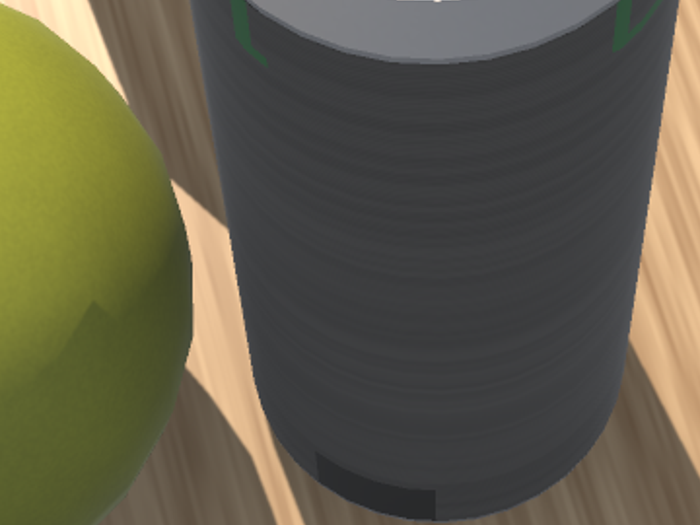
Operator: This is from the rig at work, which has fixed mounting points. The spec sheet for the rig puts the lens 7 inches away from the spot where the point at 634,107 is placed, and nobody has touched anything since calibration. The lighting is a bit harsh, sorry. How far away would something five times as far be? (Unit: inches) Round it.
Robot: 35 inches
